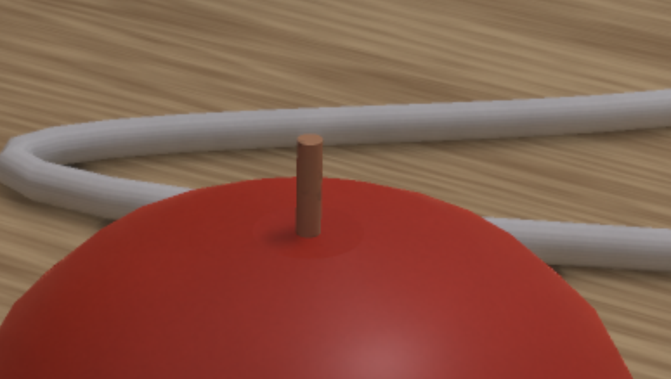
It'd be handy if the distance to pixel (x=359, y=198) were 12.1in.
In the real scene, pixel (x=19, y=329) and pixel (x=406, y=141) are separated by 7.1in, point to point.
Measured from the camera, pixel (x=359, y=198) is 9in away.
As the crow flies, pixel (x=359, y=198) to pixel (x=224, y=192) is 0.6in.
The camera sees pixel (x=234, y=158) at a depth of 15.4in.
